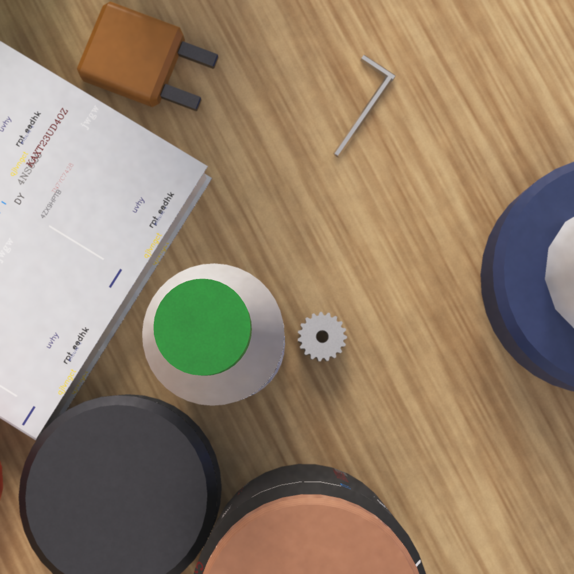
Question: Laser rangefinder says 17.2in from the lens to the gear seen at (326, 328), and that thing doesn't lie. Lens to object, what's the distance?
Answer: 17.2in.

